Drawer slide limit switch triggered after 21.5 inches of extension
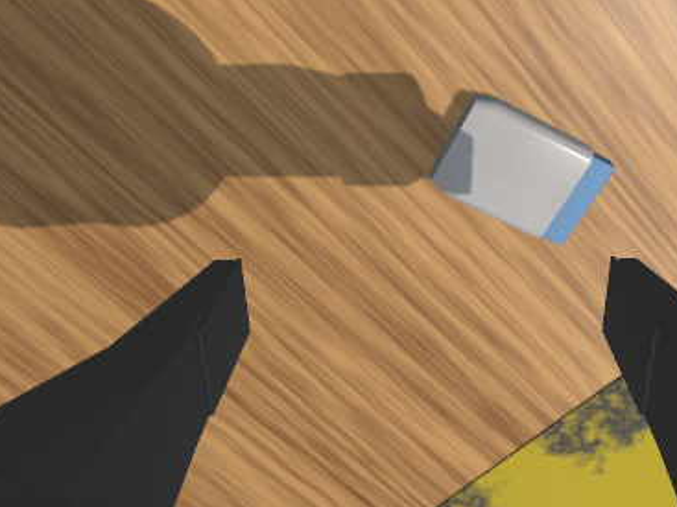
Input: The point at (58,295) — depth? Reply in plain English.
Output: Estimated at 9.2 inches.
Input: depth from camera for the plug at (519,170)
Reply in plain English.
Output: About 6.9 inches.
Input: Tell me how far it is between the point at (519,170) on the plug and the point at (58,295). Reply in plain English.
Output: approx 6.5 inches
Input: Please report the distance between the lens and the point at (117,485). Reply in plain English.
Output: 3.3 inches or so.
